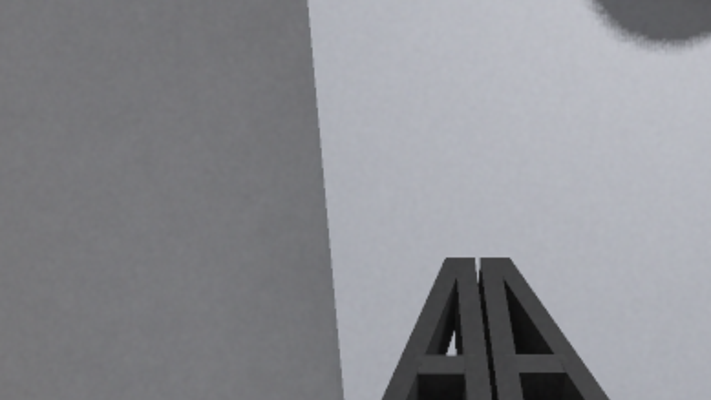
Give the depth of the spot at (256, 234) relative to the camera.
roughly 46.5 inches
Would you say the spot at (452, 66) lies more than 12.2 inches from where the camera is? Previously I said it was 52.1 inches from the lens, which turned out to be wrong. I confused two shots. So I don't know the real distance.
no
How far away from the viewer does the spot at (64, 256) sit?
roughly 46.8 inches
